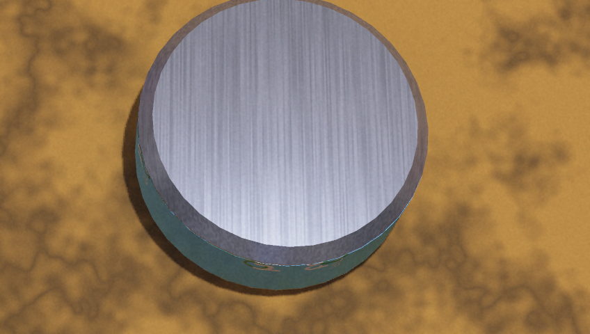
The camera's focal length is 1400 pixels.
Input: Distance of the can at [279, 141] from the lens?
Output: The depth is 39.9 cm.
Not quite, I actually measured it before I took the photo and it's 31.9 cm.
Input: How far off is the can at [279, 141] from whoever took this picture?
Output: The stated value is 31.9 cm.
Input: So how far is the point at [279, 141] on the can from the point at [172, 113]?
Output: It comes to 2.5 cm.
